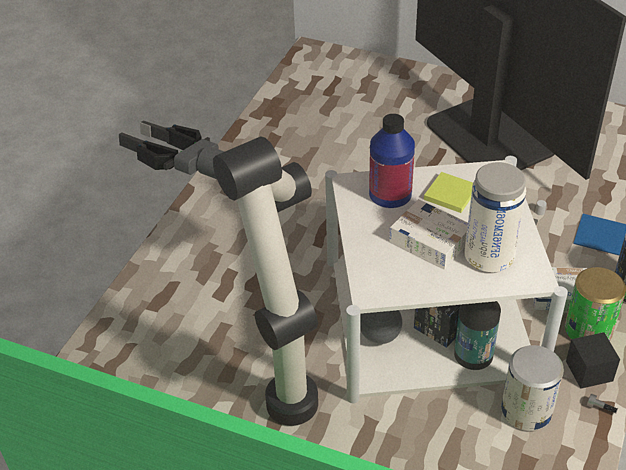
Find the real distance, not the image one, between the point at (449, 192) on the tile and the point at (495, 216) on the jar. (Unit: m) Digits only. 0.19
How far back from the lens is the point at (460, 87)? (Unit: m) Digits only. 1.95
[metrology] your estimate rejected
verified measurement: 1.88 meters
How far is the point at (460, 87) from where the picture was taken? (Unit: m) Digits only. 1.88
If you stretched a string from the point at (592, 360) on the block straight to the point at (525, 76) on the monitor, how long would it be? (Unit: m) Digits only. 0.52
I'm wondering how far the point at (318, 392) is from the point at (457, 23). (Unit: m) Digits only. 0.75
